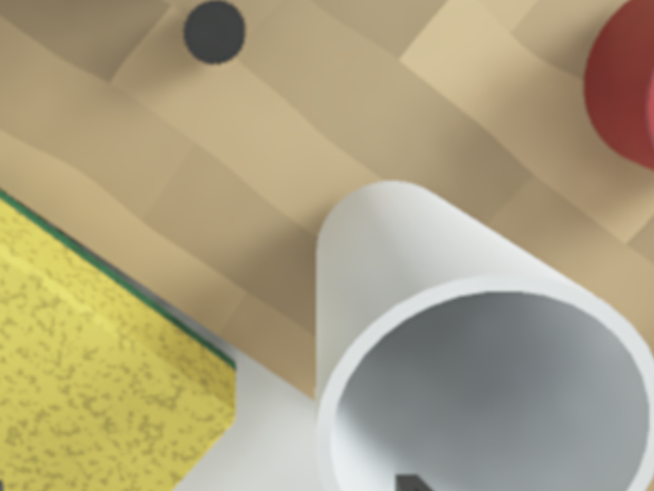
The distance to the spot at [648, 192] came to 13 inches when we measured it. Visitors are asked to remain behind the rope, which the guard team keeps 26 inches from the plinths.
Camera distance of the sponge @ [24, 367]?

11 inches

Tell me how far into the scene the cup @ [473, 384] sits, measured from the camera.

10.7 inches

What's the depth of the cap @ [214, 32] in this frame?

10.5 inches

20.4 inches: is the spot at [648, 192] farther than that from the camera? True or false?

False

